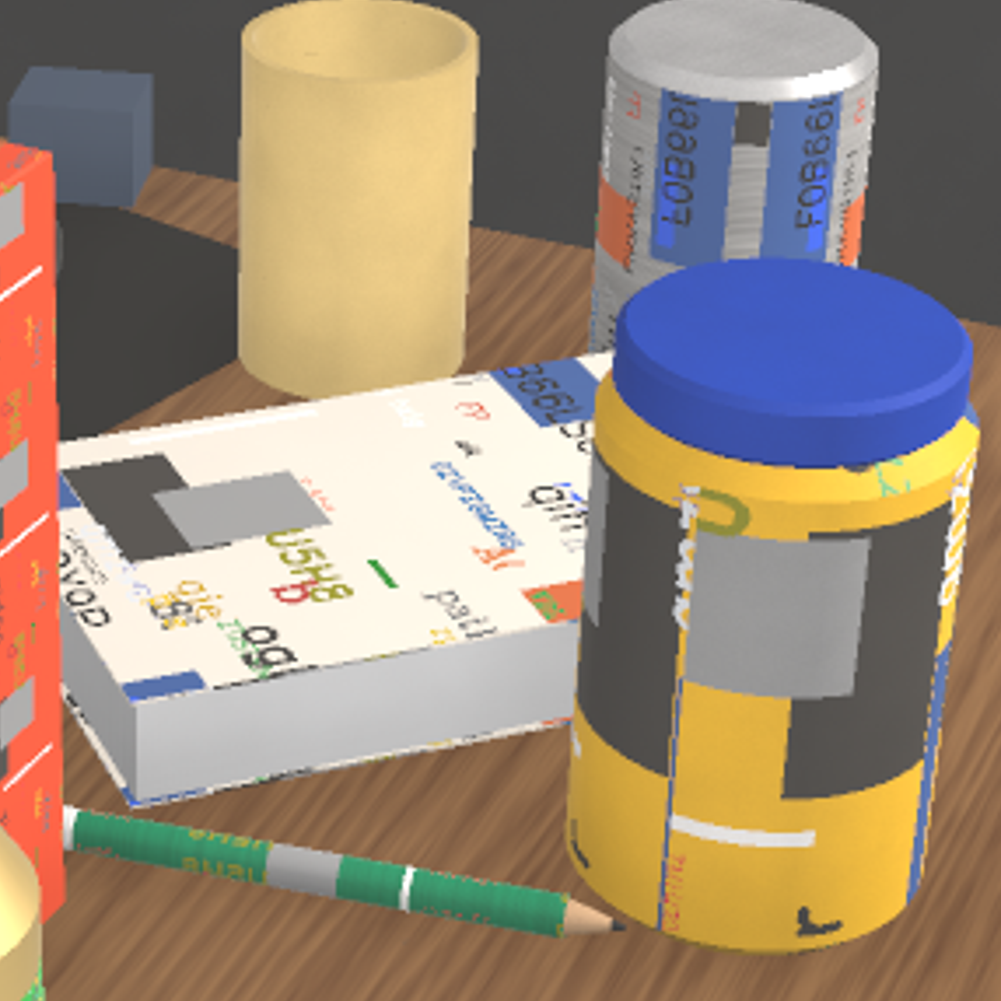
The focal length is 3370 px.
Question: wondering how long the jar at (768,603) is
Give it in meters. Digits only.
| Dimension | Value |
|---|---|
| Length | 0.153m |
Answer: 0.153

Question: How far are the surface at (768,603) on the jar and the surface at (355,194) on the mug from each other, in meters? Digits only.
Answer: 0.282

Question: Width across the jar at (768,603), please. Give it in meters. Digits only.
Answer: 0.079

